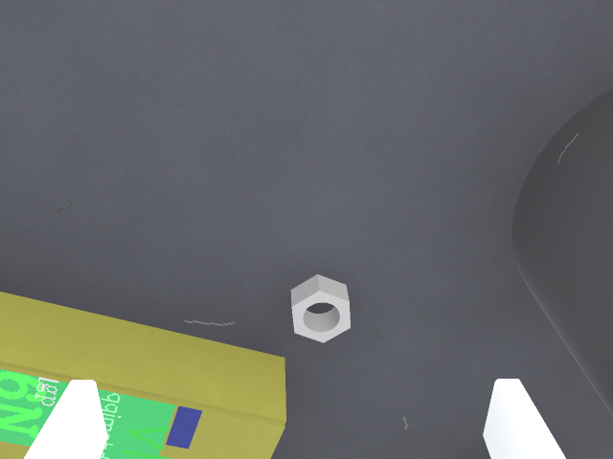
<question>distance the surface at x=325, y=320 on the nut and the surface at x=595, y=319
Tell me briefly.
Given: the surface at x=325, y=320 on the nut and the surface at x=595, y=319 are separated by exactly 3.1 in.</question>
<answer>Using the given value, 3.1 in.</answer>
